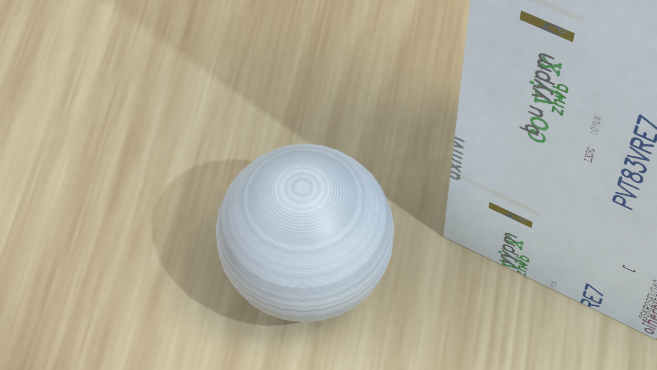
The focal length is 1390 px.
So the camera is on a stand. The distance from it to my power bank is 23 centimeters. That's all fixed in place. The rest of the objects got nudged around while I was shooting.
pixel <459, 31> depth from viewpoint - 52.1 centimeters
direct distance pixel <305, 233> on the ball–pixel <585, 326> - 10.5 centimeters
